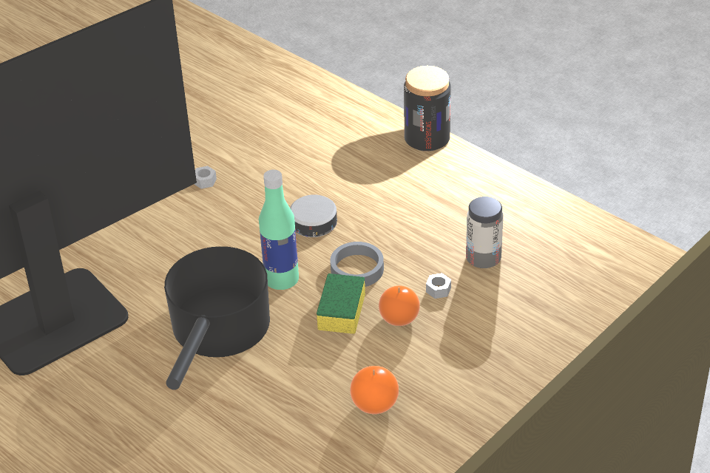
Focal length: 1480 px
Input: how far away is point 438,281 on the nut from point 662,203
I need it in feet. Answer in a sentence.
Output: Between point 438,281 on the nut and point 662,203, the distance is 4 ft.
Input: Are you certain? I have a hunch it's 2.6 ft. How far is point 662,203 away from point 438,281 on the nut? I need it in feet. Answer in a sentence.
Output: Measured in 3D, the distance from point 438,281 on the nut to point 662,203 is 4 ft.
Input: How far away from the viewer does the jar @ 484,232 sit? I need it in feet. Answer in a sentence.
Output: Along the camera's viewing axis, the jar @ 484,232 is 8.2 ft out.
